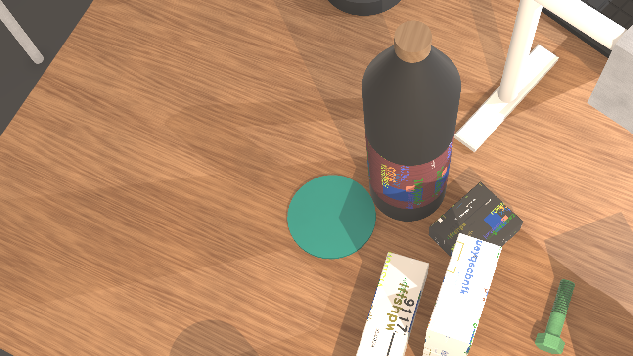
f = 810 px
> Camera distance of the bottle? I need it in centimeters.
The depth is 69.8cm.
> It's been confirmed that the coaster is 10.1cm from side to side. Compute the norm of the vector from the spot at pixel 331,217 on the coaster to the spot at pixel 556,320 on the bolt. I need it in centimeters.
It comes to 26.8cm.
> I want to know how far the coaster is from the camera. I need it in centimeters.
Depth: 92.4cm.
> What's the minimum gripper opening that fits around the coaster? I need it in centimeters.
10.1cm
